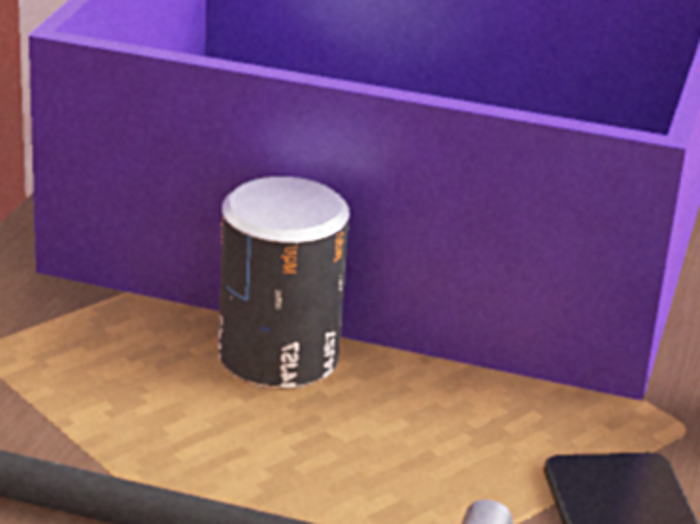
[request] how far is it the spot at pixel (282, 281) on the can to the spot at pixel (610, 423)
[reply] My estimate is 8.4 in.
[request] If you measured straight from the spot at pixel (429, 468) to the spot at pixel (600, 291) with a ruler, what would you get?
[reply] They're about 5.9 in apart.
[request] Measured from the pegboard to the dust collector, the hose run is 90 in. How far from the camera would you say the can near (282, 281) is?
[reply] Close to 41.4 in.
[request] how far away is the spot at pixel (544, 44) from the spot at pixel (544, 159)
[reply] I'd say 11.7 in.
